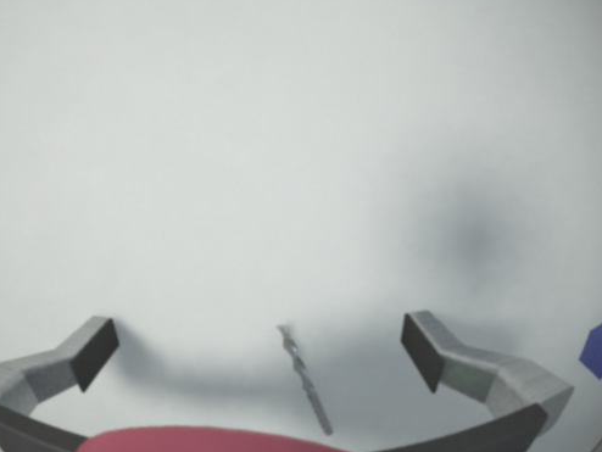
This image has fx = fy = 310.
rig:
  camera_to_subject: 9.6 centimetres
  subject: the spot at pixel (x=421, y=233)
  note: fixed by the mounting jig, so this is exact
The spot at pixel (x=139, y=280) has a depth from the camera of 9.5 centimetres.
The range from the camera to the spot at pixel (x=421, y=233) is 9.6 centimetres.
